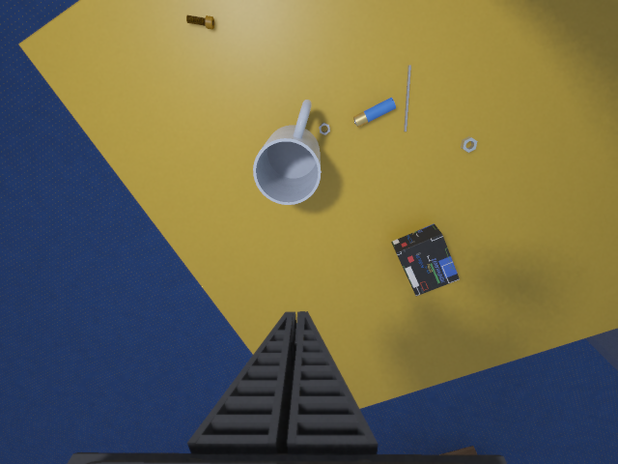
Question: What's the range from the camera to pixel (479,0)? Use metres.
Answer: about 0.364m

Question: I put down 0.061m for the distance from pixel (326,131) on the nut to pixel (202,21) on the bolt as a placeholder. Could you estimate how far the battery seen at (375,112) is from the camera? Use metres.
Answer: about 0.401m

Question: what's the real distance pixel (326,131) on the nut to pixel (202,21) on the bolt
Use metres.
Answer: about 0.183m

